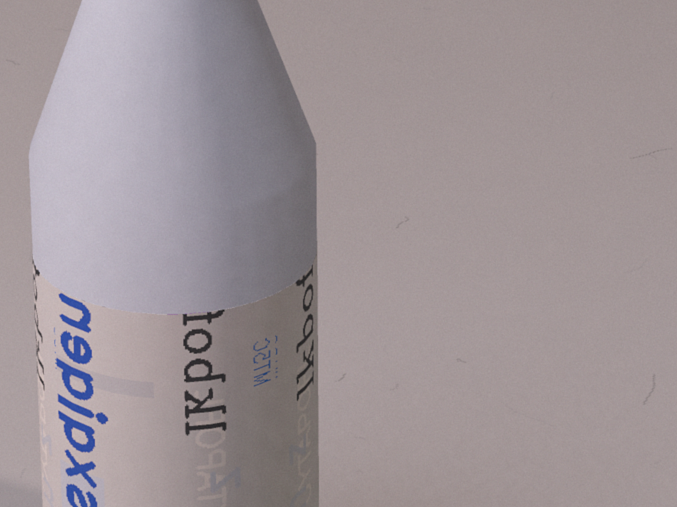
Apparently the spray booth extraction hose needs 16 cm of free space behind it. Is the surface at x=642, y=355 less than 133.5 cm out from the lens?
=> Yes.
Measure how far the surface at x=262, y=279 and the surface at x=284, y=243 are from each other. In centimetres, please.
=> 0.9 cm.
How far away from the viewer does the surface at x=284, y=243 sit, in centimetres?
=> 87.6 cm.
